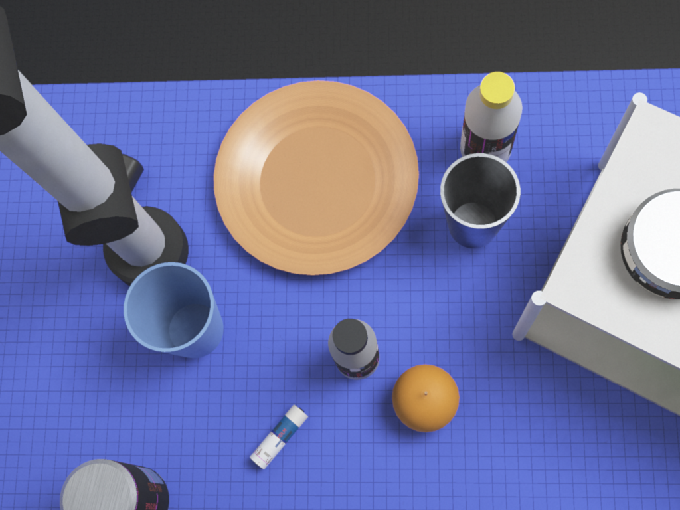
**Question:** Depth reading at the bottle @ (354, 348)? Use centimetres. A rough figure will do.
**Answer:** 83 centimetres

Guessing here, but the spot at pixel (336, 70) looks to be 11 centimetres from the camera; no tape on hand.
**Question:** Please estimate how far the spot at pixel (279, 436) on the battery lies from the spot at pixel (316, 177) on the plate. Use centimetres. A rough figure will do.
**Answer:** 27 centimetres

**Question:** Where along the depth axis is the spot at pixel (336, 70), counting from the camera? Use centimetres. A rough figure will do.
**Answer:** 177 centimetres

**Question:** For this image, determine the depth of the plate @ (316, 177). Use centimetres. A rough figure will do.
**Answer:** 100 centimetres

